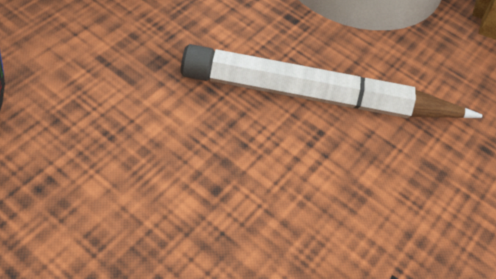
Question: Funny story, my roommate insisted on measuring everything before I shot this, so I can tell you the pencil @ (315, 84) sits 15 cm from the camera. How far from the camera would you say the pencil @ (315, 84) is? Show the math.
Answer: Distance = 15.0 cm (as stated)
No estimate is needed, so the answer is 15.0 cm.
